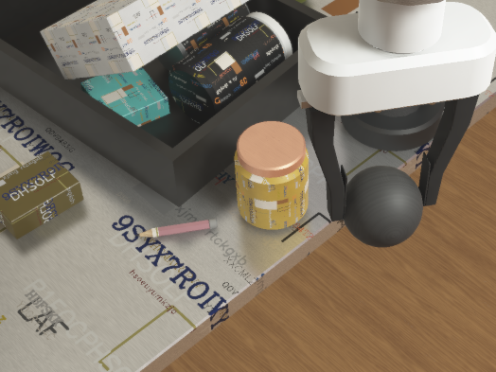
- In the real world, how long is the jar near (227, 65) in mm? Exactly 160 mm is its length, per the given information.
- 160 mm
